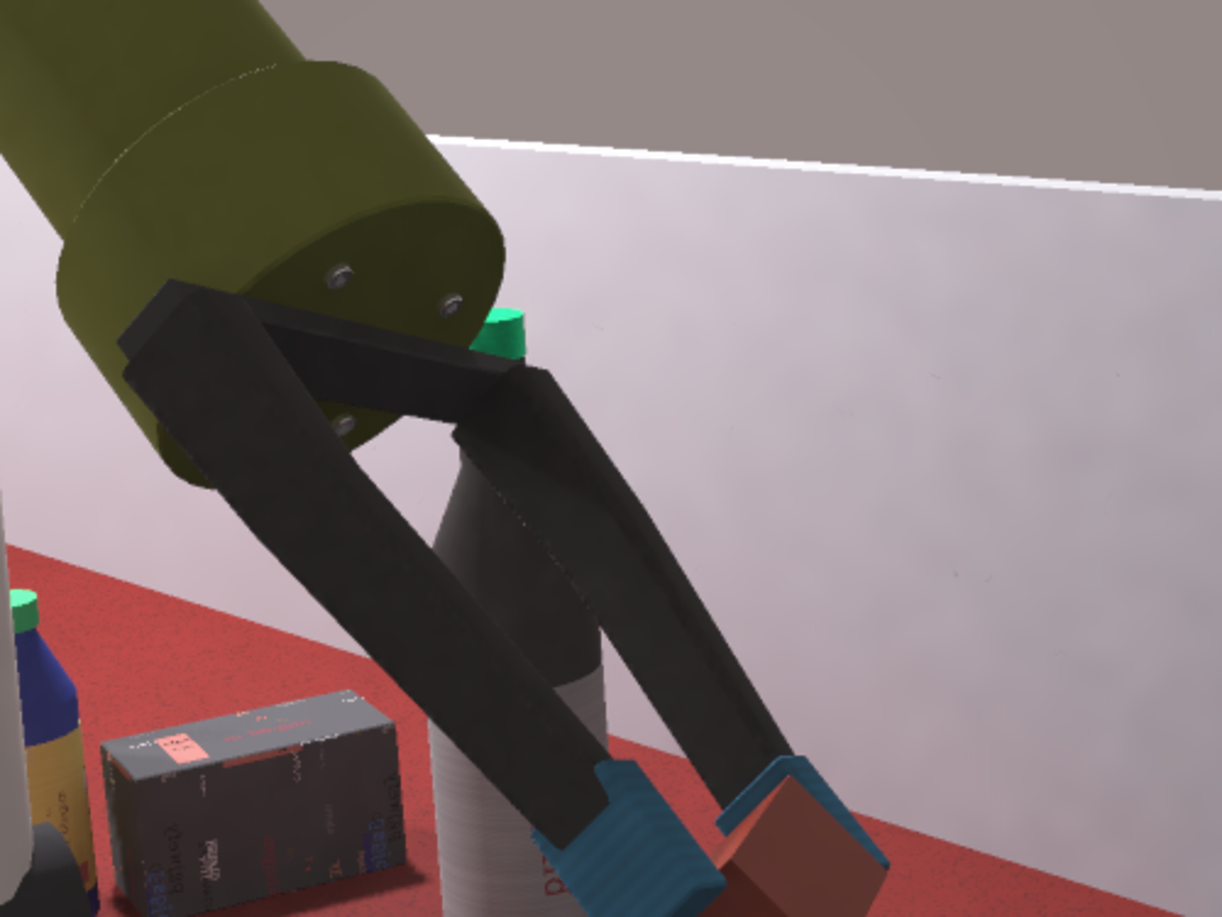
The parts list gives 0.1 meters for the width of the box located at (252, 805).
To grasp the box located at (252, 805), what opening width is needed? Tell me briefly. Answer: The answer is 0.1 meters.
